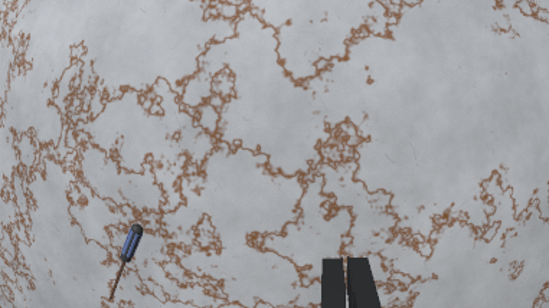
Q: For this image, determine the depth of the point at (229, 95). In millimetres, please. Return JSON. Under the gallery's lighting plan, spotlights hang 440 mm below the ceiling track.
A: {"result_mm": 223}
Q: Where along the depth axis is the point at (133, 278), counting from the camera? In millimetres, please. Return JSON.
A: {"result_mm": 256}
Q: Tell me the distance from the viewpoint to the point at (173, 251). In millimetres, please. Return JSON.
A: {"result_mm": 245}
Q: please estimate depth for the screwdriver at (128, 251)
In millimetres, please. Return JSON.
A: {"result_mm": 240}
